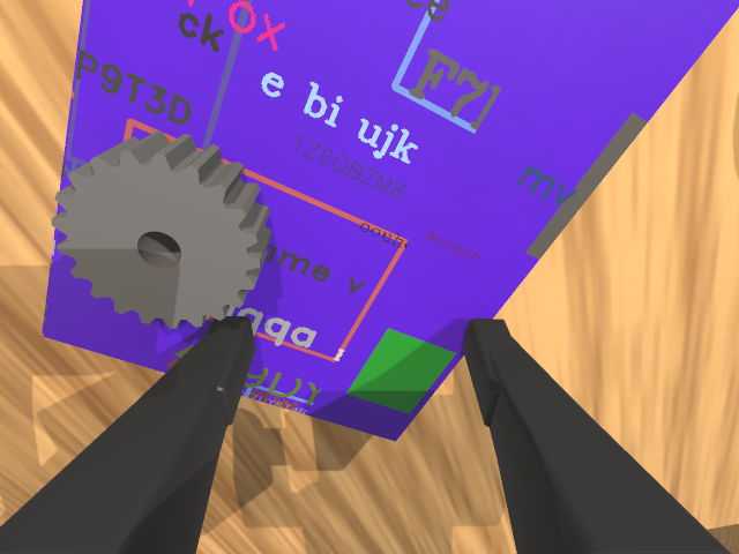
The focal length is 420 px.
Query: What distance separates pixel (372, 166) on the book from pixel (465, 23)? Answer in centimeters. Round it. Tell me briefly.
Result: Just about 3 cm.
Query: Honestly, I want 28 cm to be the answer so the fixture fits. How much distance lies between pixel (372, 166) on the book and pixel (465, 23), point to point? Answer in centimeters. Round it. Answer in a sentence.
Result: That's roughly 3 cm.
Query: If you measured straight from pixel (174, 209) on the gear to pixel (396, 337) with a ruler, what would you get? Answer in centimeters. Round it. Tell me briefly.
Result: Estimated: 7 cm.
